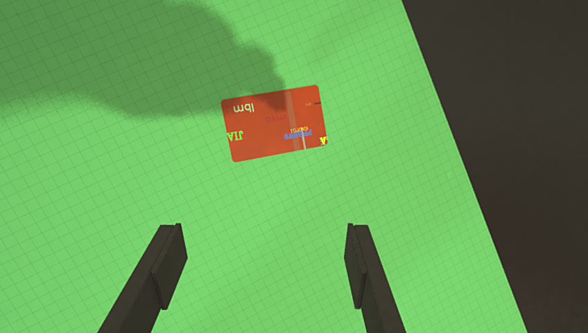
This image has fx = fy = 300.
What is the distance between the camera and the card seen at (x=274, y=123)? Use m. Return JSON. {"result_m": 0.265}
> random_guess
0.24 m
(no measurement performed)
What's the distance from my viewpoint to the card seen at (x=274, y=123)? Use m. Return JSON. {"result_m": 0.265}
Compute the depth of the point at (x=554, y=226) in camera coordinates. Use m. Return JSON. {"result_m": 1.366}
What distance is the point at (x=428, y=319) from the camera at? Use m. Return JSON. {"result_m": 0.305}
